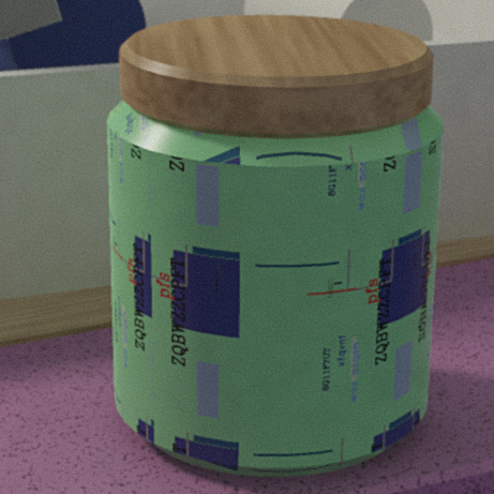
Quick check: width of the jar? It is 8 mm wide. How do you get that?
8 mm can't be right, so I'll go by the picture.
Depth ≈ 36.5 cm
Edges: (110, 245), (436, 245)
Size in the image = 436 − 110 = 326 px
Focal length ≈ 1410 px
Physical size = depth × size in the image ÷ focal length = 36.5 × 326 ÷ 1410 = 8.4 cm
